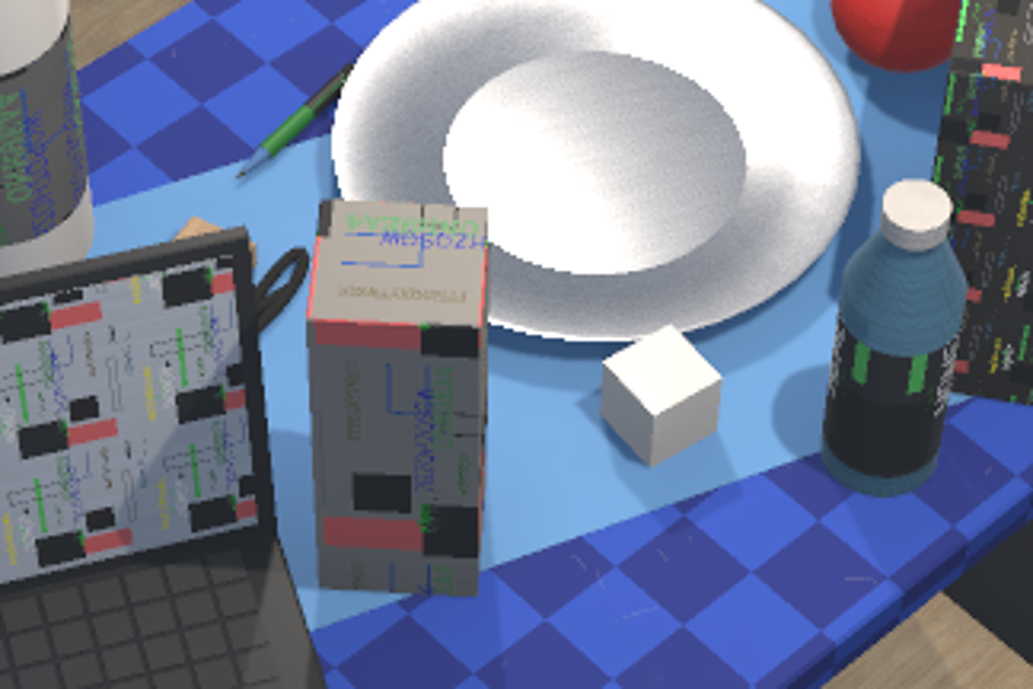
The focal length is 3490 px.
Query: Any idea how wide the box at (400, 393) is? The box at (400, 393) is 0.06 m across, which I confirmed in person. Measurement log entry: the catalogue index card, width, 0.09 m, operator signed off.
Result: 0.06 m.
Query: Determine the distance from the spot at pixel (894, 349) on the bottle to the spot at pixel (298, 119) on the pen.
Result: 0.3 m.
